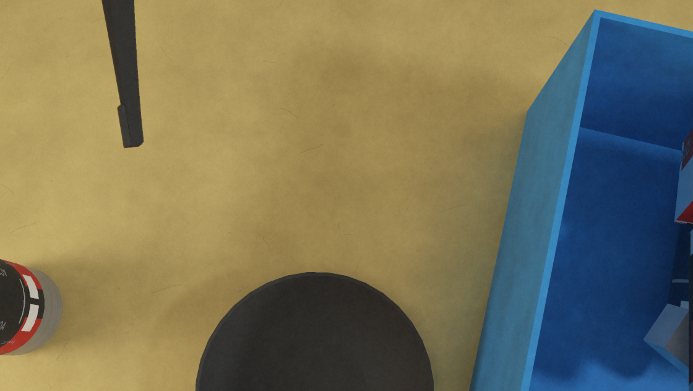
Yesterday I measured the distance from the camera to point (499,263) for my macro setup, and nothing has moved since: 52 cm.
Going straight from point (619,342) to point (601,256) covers 5.7 cm.
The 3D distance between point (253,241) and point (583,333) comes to 22.6 cm.
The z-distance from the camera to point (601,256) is 53.4 cm.
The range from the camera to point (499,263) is 52 cm.
